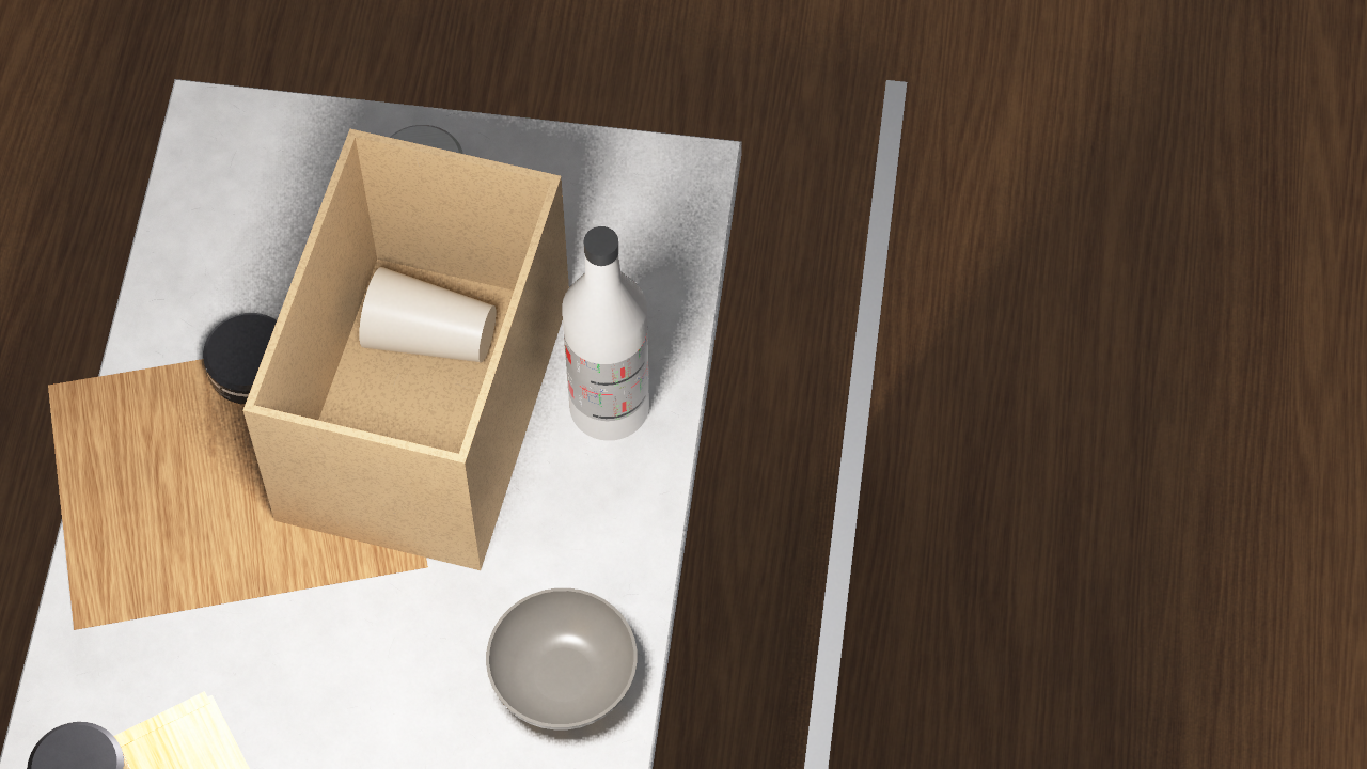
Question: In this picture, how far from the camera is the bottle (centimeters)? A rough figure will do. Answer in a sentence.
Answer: The depth of the bottle is 261 cm.

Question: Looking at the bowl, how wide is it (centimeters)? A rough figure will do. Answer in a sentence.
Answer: The width across the bowl works out to 13 cm.

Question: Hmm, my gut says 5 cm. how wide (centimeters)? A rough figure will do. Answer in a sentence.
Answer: Measured across, the bowl comes to 13 cm.

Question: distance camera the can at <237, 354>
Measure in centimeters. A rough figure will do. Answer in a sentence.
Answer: In camera coordinates, the can at <237, 354> has a depth of 278 cm.

